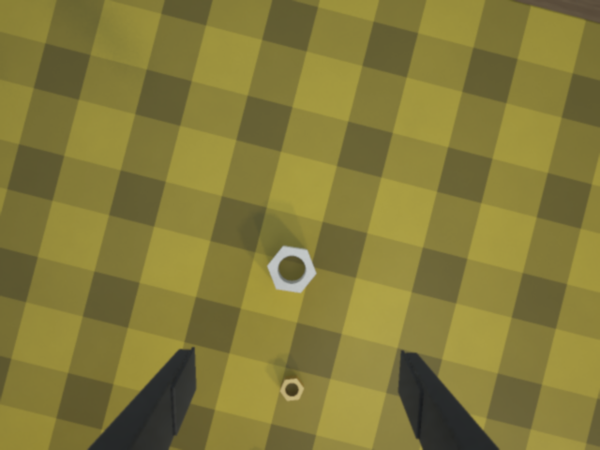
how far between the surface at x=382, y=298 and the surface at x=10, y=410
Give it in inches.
That's roughly 7.2 inches.

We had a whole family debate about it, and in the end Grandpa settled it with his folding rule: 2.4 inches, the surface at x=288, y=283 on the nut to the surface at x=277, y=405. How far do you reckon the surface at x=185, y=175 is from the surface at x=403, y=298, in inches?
Straight line: 4.7 inches.

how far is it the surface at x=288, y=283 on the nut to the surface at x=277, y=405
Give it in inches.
Using the given value, 2.4 inches.

